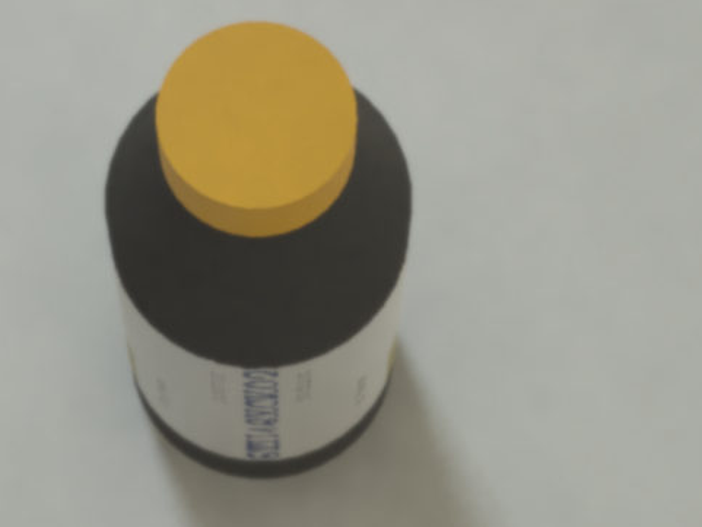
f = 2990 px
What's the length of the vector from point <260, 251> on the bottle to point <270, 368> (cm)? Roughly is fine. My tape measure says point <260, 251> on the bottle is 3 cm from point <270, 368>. 3 cm
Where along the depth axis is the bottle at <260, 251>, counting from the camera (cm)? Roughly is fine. about 41 cm
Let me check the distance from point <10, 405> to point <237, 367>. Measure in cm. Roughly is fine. about 8 cm
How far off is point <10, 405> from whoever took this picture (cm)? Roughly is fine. about 50 cm
